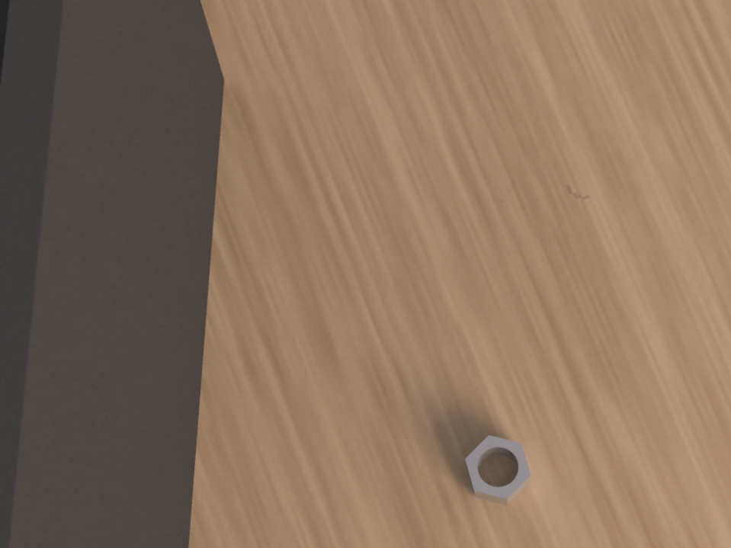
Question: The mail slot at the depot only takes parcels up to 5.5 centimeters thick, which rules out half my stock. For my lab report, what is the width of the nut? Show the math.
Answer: Depth ≈ 48.0 cm
Edge pixels: (469, 478), (527, 461)
Span in the image = √((527 - 469)² + (478 - 461)²) = 60 px
Focal length ≈ 2210 px
True span = depth × span in the image / focal length = 48.0 × 60 / 2210 = 1.3 cm
